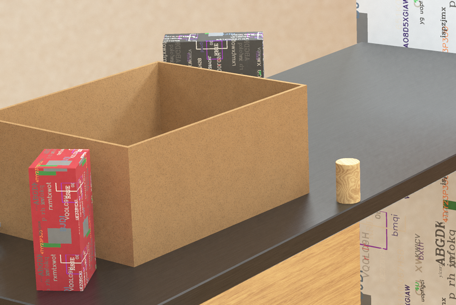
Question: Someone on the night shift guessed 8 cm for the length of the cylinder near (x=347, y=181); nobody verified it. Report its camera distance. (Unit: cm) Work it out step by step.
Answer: True size ≈ 6.8 cm
Edge pixels: (347, 158), (348, 204)
Apparent size = √((348 - 347)² + (204 - 158)²) = 46 px
Focal length ≈ 1790 px
Distance from the camera = focal length × true size / apparent size = 1790 × 6.8 / 46 = 264.6 cm
